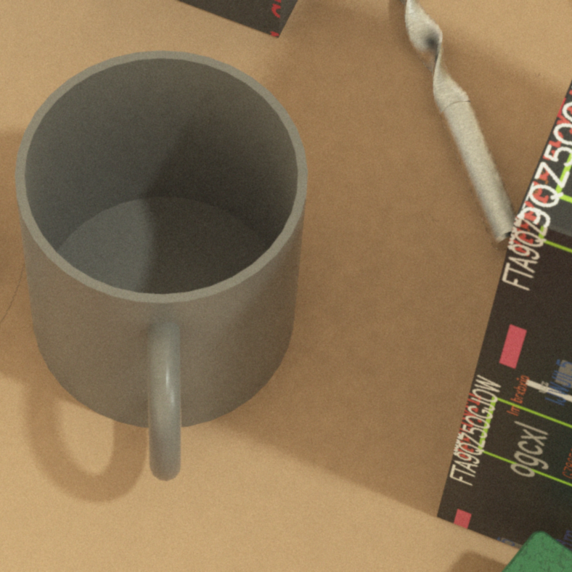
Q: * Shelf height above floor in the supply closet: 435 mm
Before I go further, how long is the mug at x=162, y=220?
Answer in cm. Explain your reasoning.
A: Depth ≈ 74.3 cm
Endpoints: (145, 52), (192, 424)
Apparent span = √((192 − 145)² + (424 − 52)²) = 375 px
Focal length ≈ 2280 px
Real span = depth × apparent span / focal length = 74.3 × 375 / 2280 = 12.2 cm
